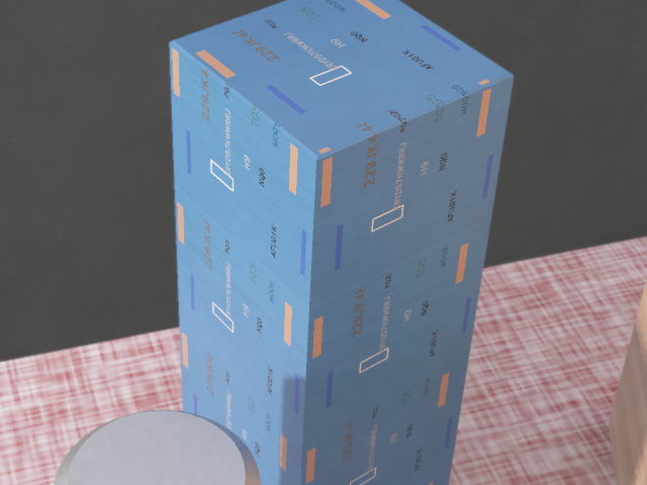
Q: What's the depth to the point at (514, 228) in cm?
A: Close to 110.9 centimetres.
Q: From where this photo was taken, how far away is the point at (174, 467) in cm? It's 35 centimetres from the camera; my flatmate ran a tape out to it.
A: Using the given value, 35 centimetres.
